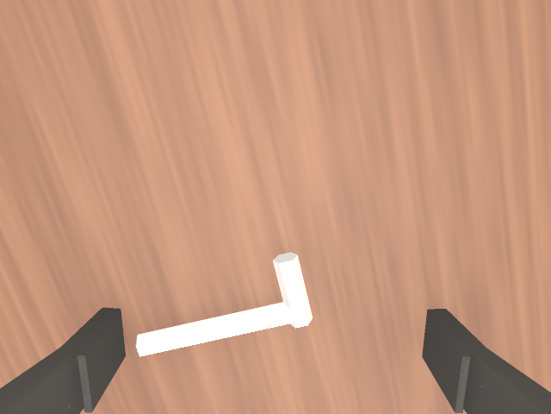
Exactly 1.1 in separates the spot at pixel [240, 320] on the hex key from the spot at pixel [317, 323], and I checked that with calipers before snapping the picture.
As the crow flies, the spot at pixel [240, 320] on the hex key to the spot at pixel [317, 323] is 1.1 in.
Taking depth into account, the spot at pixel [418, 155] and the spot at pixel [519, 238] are 1.8 in apart.
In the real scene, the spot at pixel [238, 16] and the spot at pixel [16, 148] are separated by 3.1 in, point to point.
